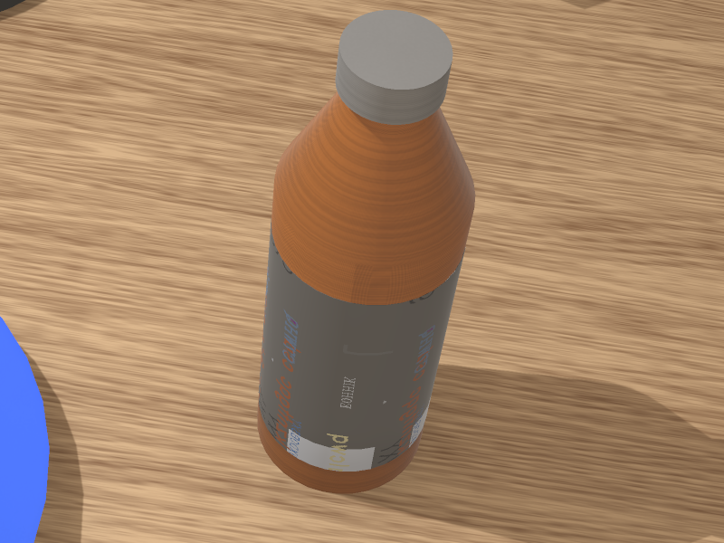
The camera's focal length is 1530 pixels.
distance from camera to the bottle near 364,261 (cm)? ~42.6 centimetres
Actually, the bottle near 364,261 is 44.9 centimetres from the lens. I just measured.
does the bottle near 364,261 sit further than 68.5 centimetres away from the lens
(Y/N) N
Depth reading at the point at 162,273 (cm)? ~60.8 centimetres
